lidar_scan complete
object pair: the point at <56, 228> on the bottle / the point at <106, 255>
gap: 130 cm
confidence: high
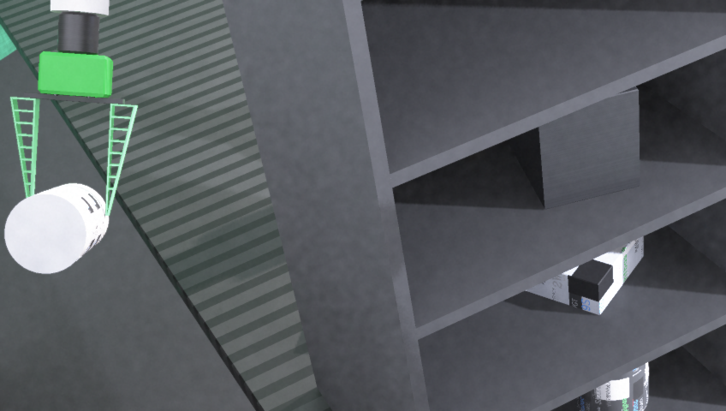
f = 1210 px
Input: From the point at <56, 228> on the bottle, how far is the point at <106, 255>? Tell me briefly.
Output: From the point at <56, 228> on the bottle to the point at <106, 255> it is 130 cm.
